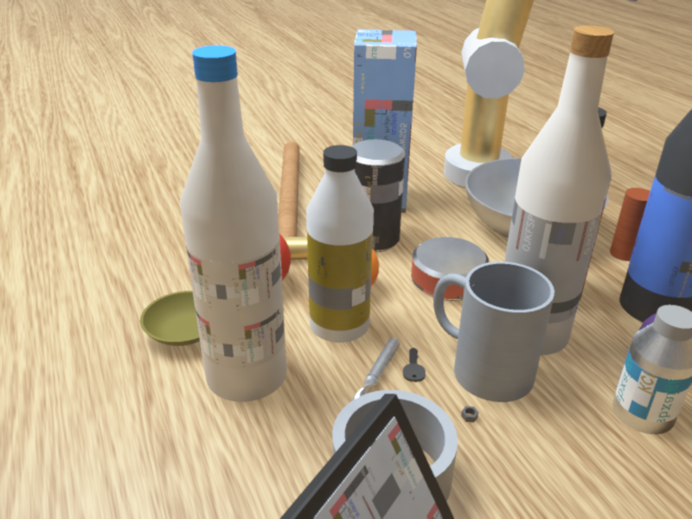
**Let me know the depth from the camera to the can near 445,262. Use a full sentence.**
Relative to the camera, the can near 445,262 sits at a depth of 28.4 in.

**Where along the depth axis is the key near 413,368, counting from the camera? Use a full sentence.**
The key near 413,368 sits 24.6 in from the camera.

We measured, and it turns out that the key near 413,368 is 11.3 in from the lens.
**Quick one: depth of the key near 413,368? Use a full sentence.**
The range from the camera to the key near 413,368 is 11.3 in.

